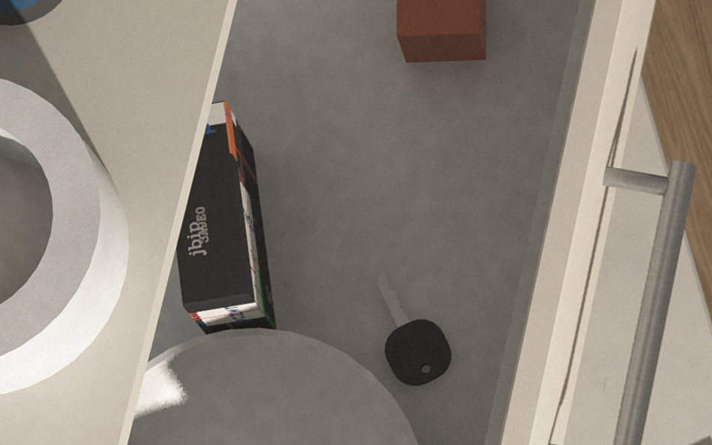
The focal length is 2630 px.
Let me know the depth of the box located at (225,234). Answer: about 106.1 centimetres
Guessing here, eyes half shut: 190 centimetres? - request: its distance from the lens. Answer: about 106.1 centimetres
